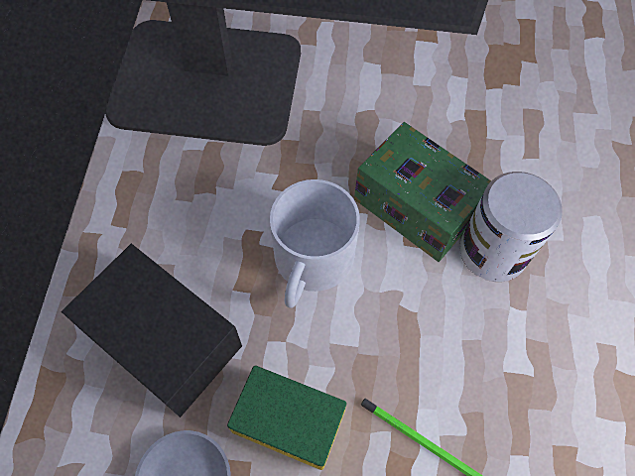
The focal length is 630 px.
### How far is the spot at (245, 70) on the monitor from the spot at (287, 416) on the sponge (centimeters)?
42.9cm

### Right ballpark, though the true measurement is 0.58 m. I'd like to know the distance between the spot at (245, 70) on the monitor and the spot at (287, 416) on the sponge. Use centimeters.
58cm

